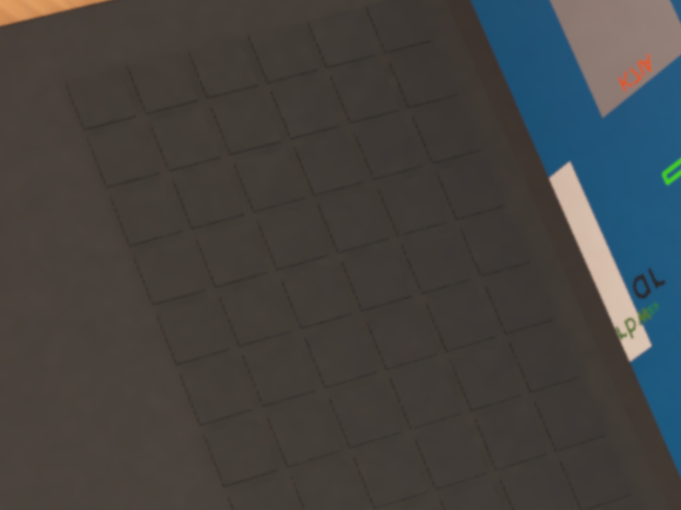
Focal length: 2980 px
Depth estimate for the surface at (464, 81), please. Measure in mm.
892 millimetres
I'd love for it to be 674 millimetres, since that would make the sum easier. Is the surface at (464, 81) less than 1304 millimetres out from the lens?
Yes
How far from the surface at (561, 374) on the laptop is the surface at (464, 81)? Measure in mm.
97 millimetres
